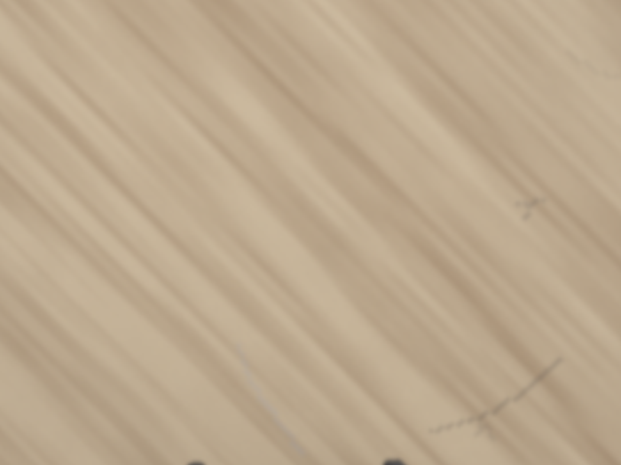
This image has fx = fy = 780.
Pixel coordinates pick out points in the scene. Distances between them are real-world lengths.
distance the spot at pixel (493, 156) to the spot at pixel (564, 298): 24 mm.
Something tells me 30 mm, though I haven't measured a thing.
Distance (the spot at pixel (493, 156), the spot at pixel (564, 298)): 24 mm.
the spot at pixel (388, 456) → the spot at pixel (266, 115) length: 56 mm.
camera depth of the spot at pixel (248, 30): 119 mm.
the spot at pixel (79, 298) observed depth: 122 mm.
